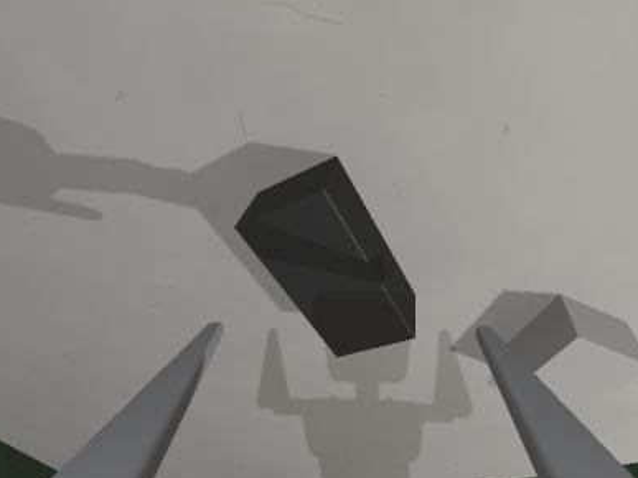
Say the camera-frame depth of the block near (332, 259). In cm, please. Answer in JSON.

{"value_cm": 15.1}

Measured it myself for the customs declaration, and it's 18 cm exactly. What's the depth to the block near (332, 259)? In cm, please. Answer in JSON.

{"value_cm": 18}

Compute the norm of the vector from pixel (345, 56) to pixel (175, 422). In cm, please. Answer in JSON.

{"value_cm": 14.7}

